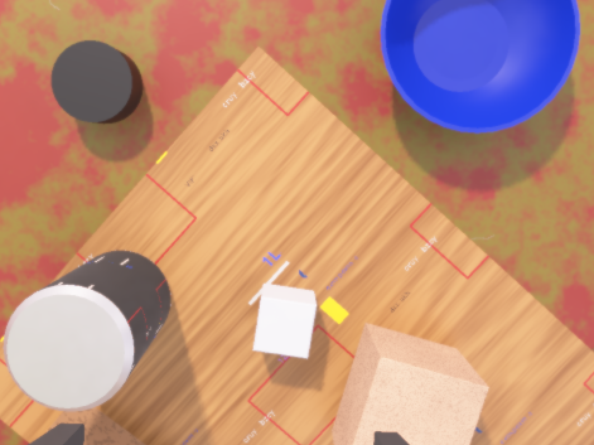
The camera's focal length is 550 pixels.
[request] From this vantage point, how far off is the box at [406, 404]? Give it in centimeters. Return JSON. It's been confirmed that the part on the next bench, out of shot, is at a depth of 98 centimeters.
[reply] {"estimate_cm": 36}
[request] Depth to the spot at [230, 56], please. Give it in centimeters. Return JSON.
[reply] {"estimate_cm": 39}
